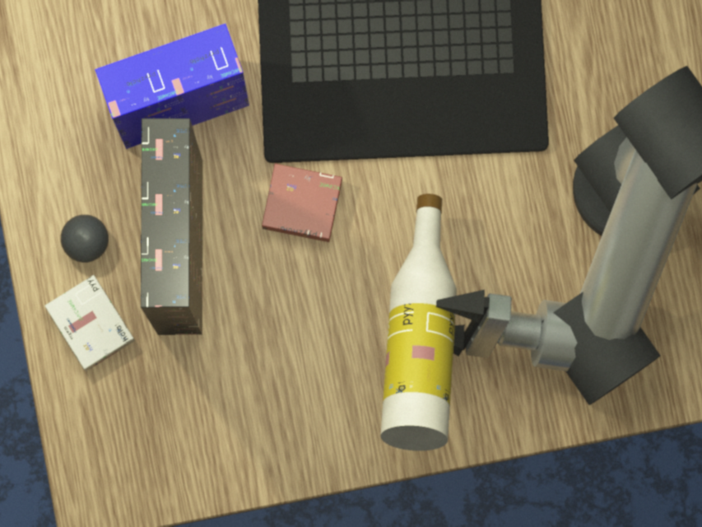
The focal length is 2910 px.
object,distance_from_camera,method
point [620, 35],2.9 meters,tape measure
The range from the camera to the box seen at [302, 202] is 2.9 meters.
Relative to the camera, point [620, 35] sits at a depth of 2.9 meters.
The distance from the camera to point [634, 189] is 2.7 meters.
